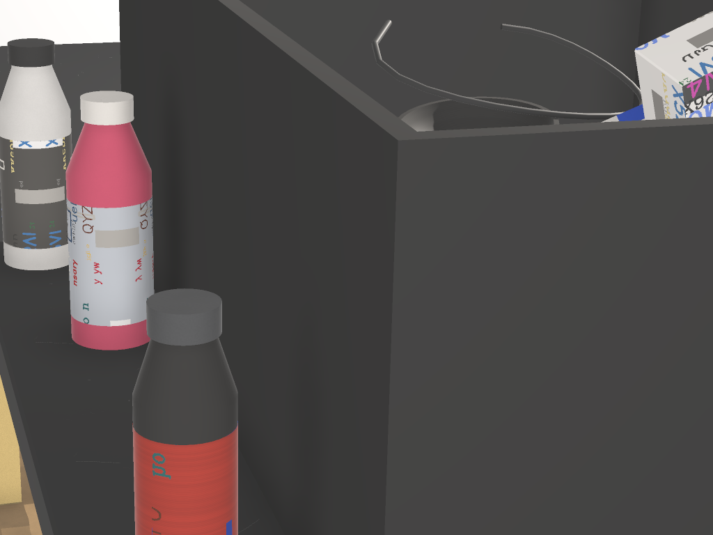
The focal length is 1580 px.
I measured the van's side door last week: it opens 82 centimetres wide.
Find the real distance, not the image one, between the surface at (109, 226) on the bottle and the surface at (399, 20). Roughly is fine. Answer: 33 centimetres.
